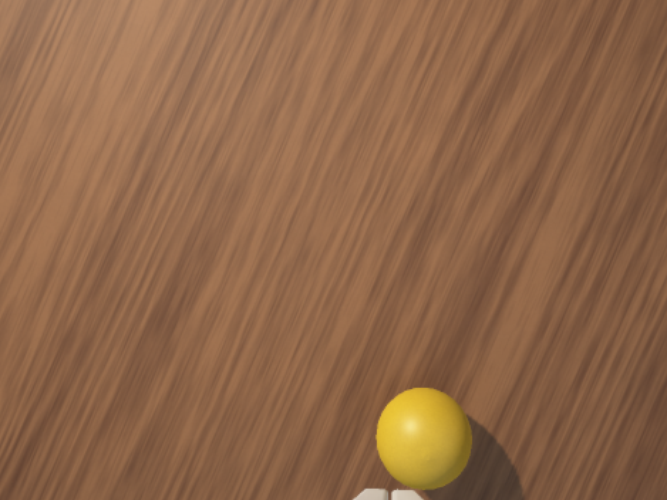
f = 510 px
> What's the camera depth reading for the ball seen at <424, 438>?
209 millimeters
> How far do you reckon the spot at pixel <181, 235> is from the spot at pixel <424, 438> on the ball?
151 millimeters
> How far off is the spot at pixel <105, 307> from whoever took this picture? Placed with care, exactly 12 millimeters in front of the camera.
It looks closer to 267 millimeters, so I'd double-check that 12 millimeters.
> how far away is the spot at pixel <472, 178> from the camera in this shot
245 millimeters
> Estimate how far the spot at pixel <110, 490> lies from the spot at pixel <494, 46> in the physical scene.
291 millimeters
